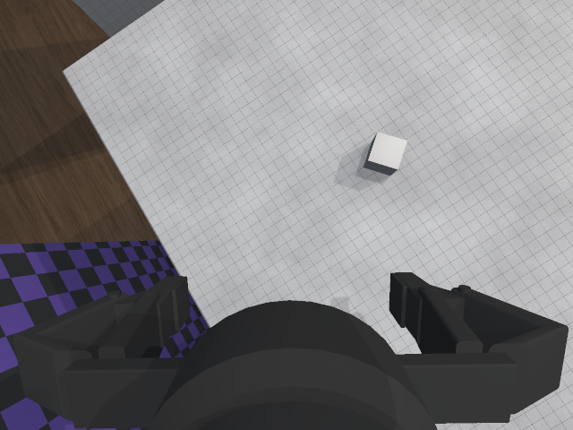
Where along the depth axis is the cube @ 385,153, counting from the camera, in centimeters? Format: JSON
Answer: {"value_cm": 21.7}
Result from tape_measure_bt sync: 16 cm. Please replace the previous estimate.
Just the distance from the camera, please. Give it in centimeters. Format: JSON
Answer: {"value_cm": 16}
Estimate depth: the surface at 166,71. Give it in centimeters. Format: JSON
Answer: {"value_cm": 19.3}
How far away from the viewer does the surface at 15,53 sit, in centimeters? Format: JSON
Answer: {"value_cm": 80.4}
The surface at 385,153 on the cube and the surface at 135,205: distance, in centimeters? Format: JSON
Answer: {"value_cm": 72.1}
